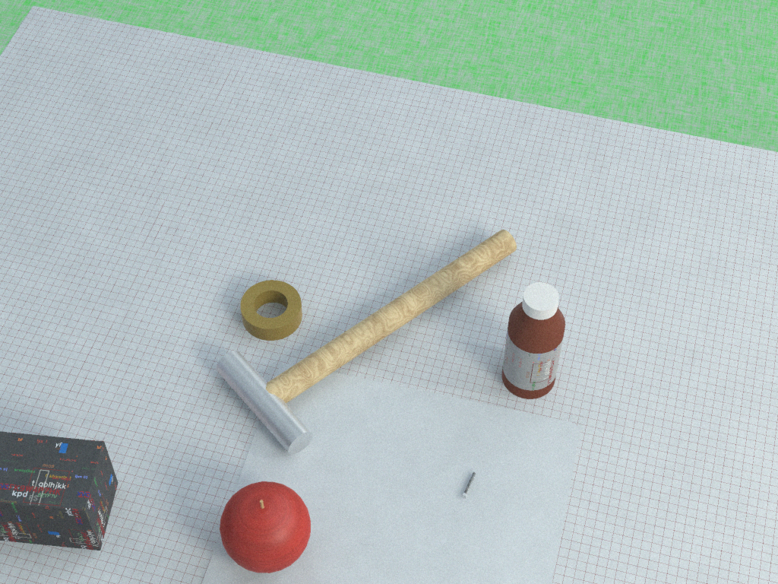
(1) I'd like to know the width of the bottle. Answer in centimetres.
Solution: Approx. 4.8 cm
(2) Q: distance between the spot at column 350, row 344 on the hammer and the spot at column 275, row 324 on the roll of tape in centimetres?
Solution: Approx. 7.6 cm
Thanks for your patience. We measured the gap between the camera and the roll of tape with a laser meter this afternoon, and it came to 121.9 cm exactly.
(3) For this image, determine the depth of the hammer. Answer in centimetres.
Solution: Approx. 119.8 cm
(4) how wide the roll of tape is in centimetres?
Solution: Approx. 5.5 cm
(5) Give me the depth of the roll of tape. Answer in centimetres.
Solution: 121.9 cm
